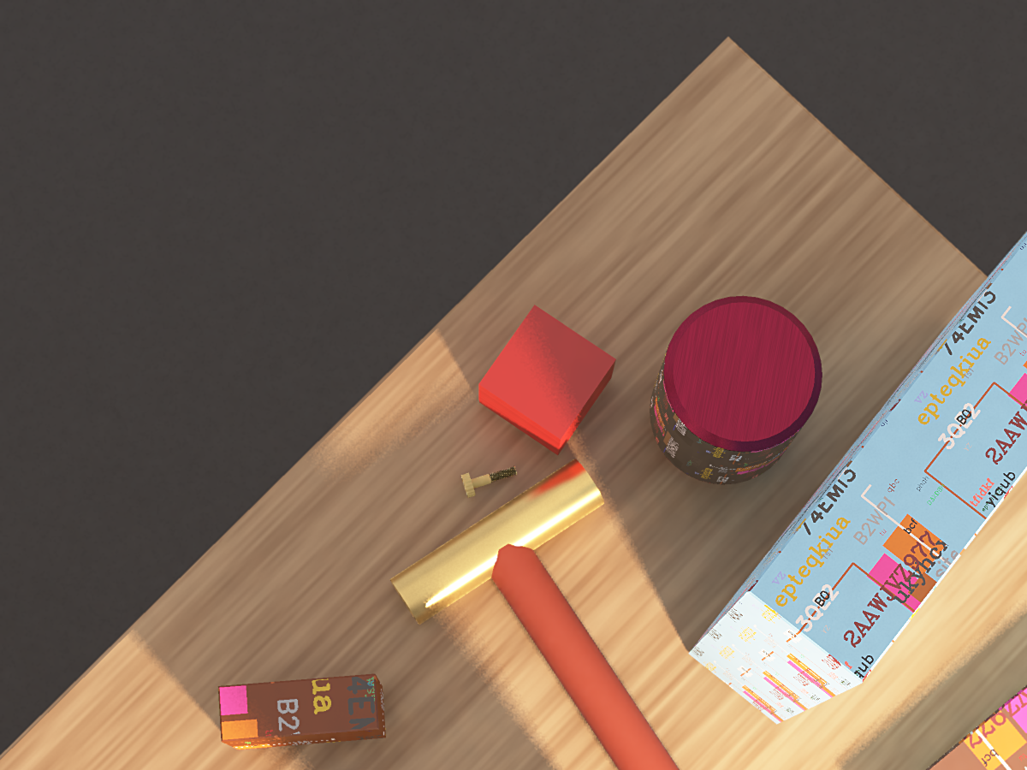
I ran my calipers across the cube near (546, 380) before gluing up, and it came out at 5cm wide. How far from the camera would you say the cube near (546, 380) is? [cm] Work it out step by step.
Physical span = 5.0 cm (given)
Opposite edges: (502, 350), (589, 409)
Span in pixels = √((589 - 502)² + (409 - 350)²) = 105 px
Focal length ≈ 2490 px
Depth = focal length · physical span / span in pixels = 2490 · 5.0 / 105 = 118.6 cm
